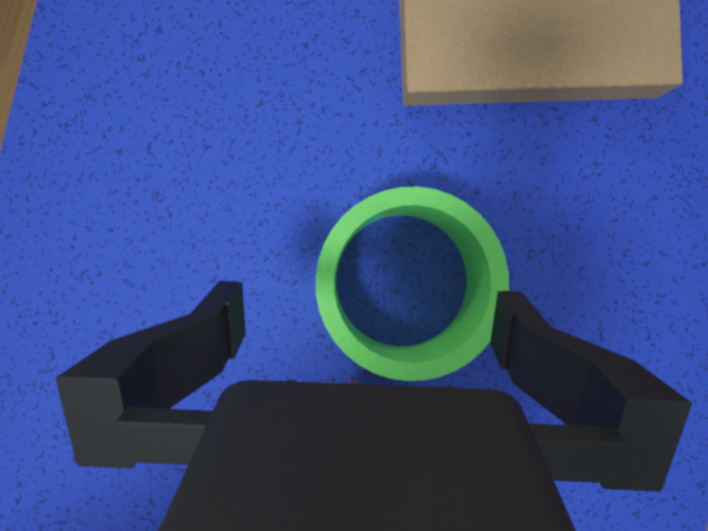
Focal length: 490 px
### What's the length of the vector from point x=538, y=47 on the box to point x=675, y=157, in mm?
107 millimeters

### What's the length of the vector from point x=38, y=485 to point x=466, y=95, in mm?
327 millimeters

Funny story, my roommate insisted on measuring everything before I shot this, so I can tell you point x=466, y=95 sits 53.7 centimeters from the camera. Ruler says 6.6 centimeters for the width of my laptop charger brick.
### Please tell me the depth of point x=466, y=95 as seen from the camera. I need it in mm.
537 millimeters

